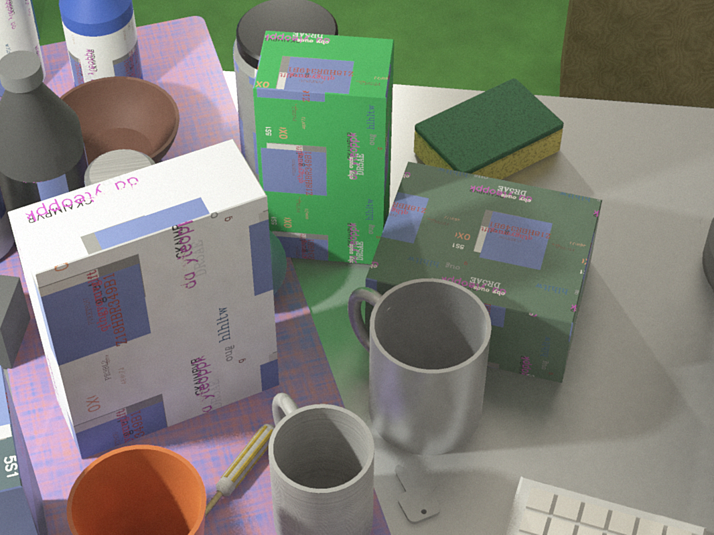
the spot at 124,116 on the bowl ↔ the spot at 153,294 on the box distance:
35 cm
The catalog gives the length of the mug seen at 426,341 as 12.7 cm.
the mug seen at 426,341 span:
12.7 cm
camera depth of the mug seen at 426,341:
109 cm
